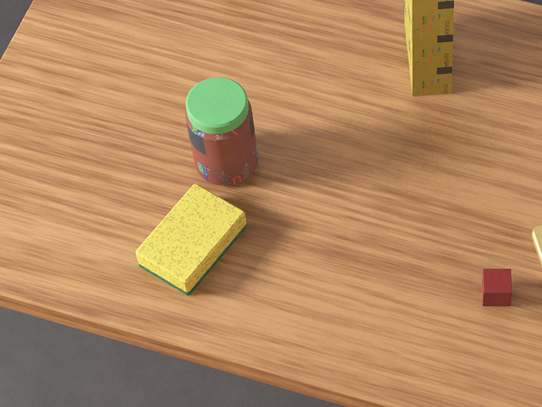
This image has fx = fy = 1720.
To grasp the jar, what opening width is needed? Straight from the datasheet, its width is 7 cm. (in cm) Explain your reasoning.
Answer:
Physical span ≈ 7.0 cm, as given
So the width is 7.0 cm.
